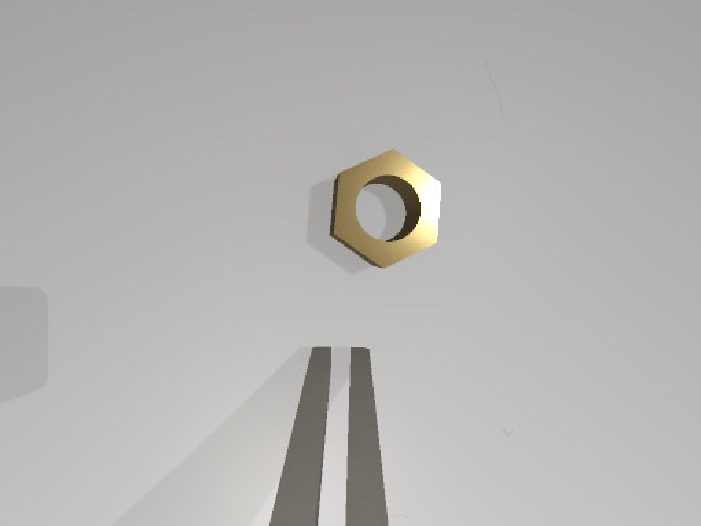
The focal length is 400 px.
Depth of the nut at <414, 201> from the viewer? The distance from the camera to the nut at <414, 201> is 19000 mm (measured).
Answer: I think there's been a mix-up: it looks like 152 mm, not 19000 mm.
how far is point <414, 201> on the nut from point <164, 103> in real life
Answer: 106 mm.
